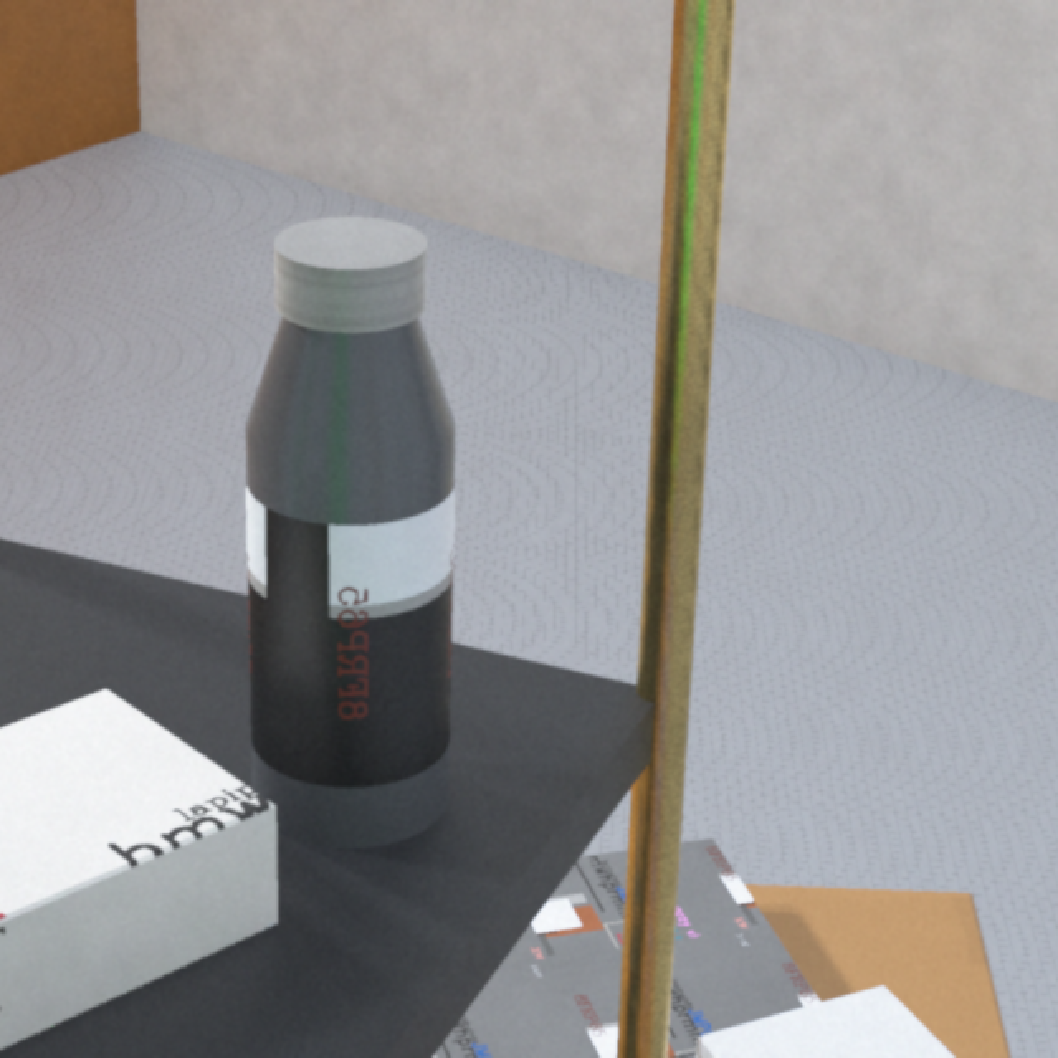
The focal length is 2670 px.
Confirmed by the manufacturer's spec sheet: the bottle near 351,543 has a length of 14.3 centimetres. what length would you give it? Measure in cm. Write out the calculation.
Physical span = 14.3 cm, as given
So the length is 14.3 cm.
